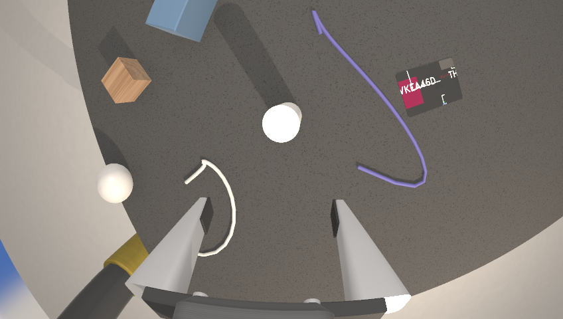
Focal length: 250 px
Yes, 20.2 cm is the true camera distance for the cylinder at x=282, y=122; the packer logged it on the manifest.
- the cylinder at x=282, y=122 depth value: 20.2 cm.
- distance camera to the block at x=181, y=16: 20.5 cm.
